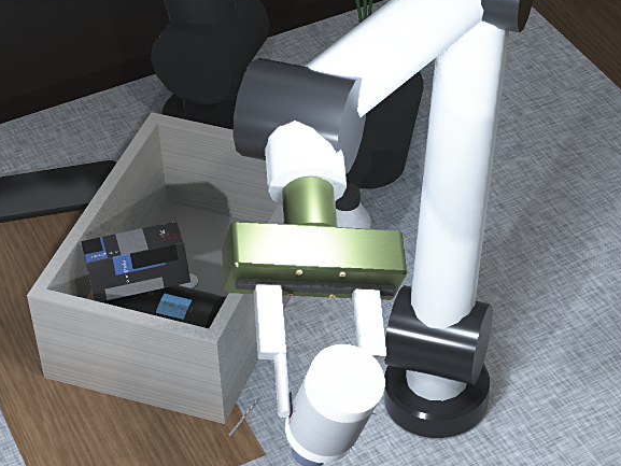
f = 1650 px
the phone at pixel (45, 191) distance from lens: 191.1 cm
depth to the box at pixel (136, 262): 164.5 cm
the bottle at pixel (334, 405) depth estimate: 114.9 cm
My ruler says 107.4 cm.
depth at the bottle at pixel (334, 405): 107.4 cm
